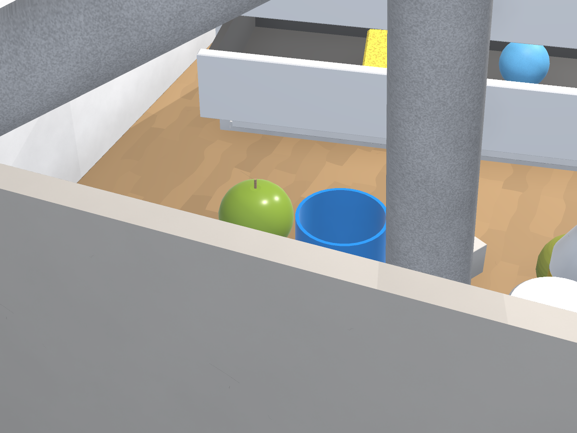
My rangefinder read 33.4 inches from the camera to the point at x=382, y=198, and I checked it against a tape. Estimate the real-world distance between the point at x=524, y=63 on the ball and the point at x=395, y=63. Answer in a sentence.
The direct distance between the point at x=524, y=63 on the ball and the point at x=395, y=63 works out to 16.2 inches.
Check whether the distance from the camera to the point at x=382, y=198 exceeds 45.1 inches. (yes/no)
No
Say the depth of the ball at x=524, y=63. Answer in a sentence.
Along the camera's viewing axis, the ball at x=524, y=63 is 31.7 inches out.
